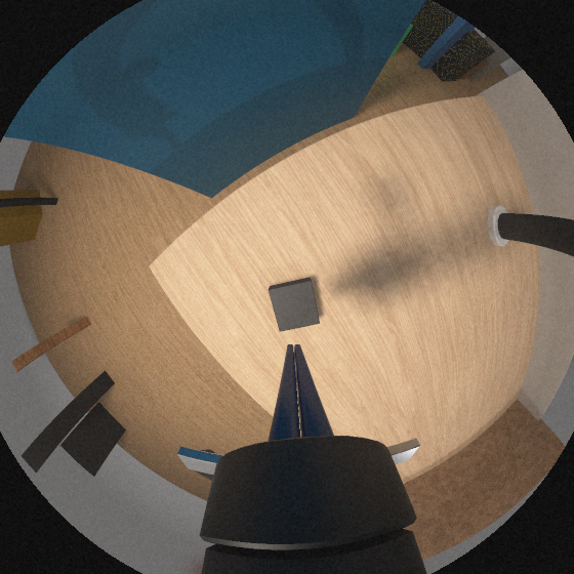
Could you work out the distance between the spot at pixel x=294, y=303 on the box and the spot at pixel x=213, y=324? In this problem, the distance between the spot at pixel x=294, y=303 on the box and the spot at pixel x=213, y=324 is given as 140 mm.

According to the information above, 140 mm.

